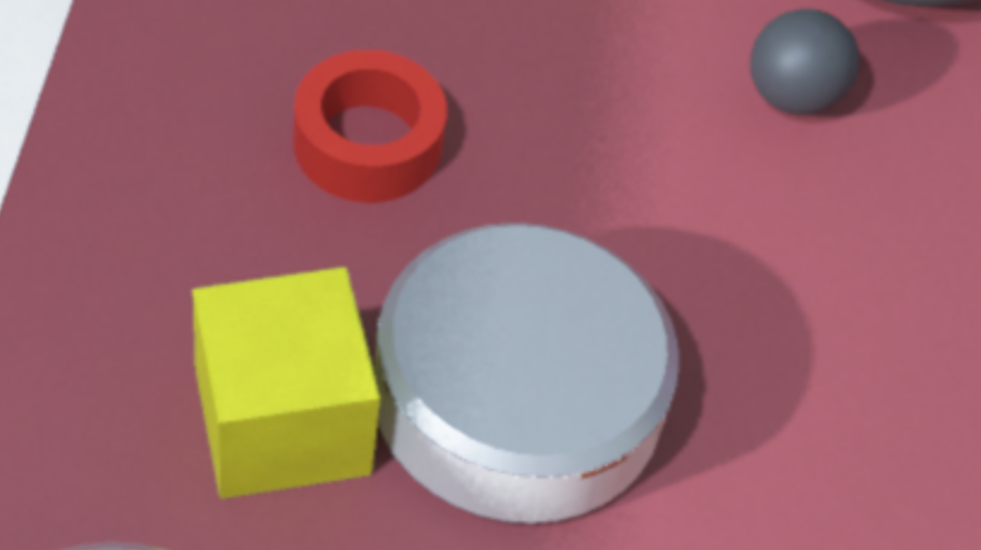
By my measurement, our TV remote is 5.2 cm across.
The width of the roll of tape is 4.7 cm.
